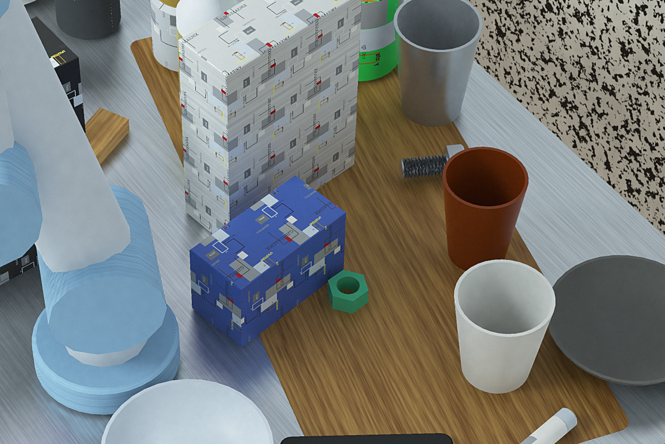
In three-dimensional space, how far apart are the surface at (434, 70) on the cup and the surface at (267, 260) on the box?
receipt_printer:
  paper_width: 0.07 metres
~0.28 metres
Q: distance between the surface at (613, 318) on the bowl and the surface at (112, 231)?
~0.46 metres
